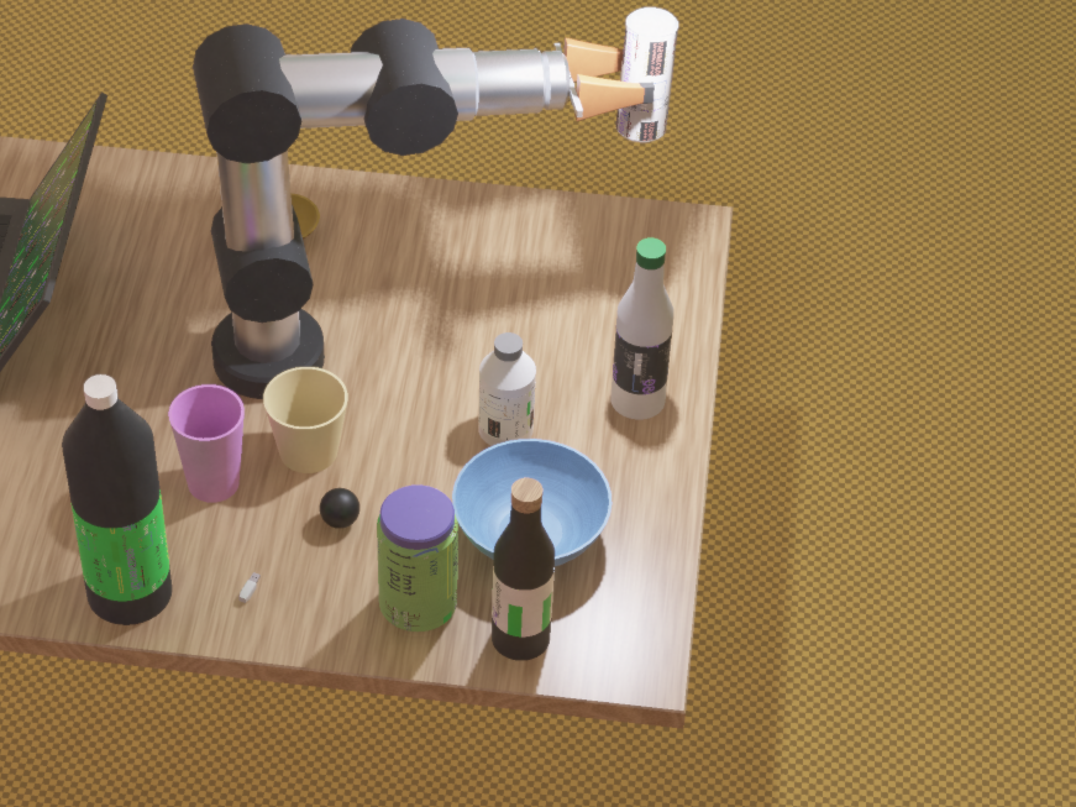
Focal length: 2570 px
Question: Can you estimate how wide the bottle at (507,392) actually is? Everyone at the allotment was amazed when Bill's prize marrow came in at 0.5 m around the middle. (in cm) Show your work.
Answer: Distance from the camera ≈ 271.3 cm
Edge pixels: (480, 388), (534, 390)
Size in the image = √((534 - 480)² + (390 - 388)²) = 54 px
Actual size = distance from the camera · size in the image / focal length = 271.3 · 54 / 2570 = 5.7 cm
